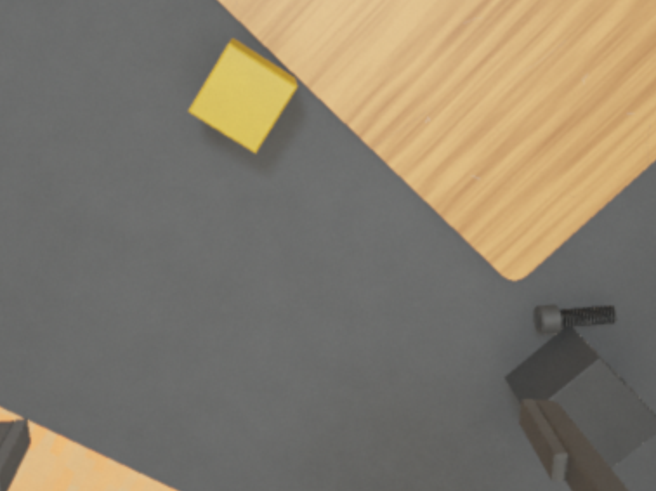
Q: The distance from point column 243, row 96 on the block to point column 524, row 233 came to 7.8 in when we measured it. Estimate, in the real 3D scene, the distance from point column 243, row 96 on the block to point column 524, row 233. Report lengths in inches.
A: The answer is 7.8 in.
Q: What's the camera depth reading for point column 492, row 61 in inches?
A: That's 17.2 in.
